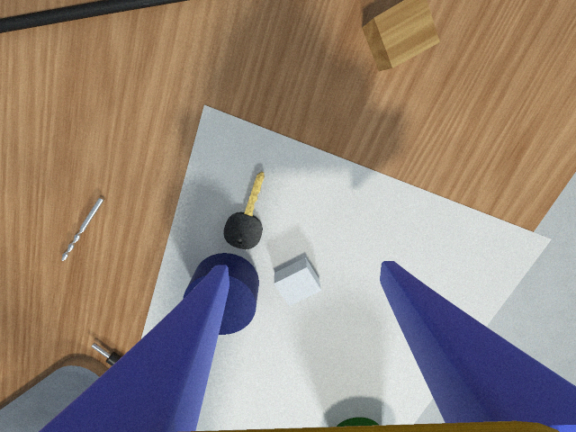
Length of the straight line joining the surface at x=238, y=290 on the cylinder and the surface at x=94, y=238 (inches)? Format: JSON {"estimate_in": 4.6}
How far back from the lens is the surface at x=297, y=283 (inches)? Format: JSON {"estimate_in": 9.2}
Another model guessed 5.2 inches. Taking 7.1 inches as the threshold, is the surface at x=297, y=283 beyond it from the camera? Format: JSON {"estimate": true}
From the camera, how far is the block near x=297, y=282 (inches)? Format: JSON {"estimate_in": 9.2}
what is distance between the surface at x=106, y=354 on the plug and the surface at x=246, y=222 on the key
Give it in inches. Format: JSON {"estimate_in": 6.7}
